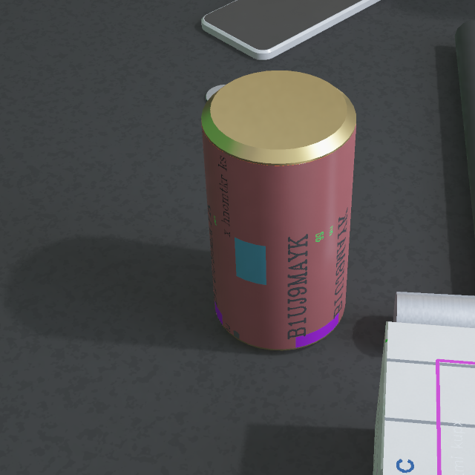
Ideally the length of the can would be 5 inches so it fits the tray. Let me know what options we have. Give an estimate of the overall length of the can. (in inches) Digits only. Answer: 5.2
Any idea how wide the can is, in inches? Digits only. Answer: 2.5
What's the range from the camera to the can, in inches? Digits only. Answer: 15.8
